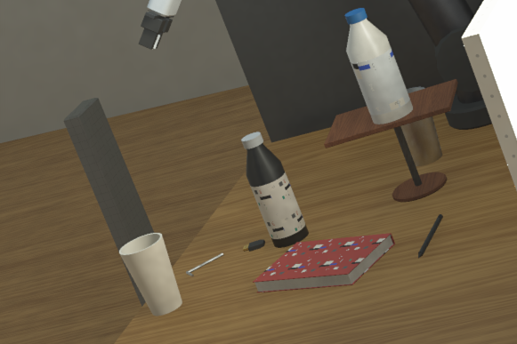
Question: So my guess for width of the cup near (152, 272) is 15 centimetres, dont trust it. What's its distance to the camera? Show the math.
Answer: Actual size ≈ 5.6 cm
Endpoints: (134, 281), (172, 268)
Size in the image = √((172 − 134)² + (281 − 268)²) = 40 px
Focal length ≈ 1960 px
Distance from the camera = focal length × actual size ÷ size in the image = 1960 × 5.6 ÷ 40 = 274.4 cm
